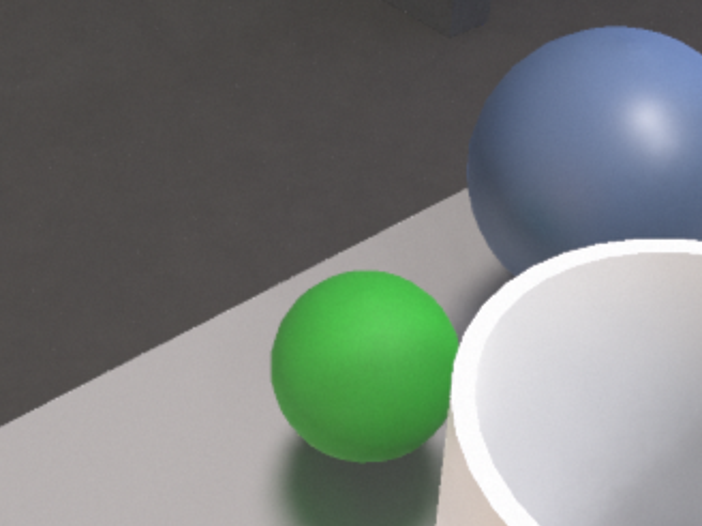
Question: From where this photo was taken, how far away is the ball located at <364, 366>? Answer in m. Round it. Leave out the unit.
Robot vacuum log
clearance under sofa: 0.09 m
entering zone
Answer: 0.22

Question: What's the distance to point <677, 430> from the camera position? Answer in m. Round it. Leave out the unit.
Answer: 0.2

